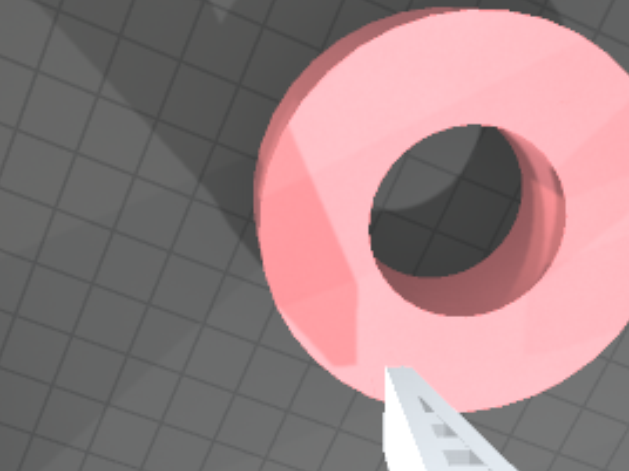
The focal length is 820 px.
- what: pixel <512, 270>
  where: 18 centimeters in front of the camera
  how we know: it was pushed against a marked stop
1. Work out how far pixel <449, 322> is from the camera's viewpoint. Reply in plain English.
The z-distance from the camera to pixel <449, 322> is 17 centimeters.
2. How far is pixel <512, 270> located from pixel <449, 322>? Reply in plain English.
As the crow flies, pixel <512, 270> to pixel <449, 322> is 2.1 centimeters.
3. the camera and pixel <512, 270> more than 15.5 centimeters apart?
yes
